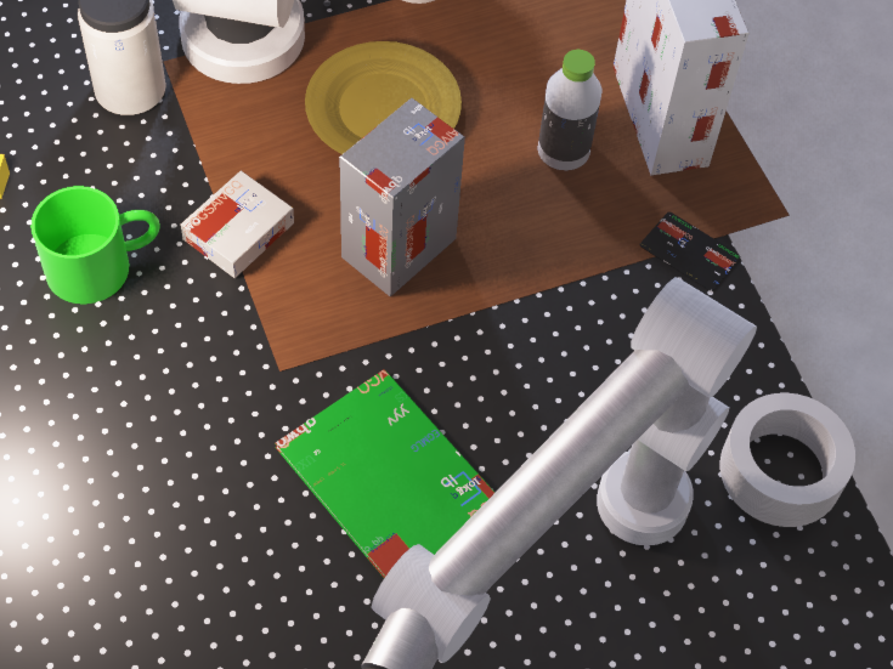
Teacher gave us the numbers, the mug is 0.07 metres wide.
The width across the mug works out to 0.07 metres.
